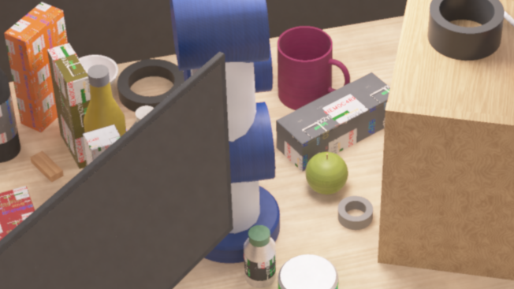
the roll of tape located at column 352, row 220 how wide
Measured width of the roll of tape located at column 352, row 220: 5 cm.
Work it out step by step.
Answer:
Actual span = 5.0 cm (from the question)
So the width is 5.0 cm.
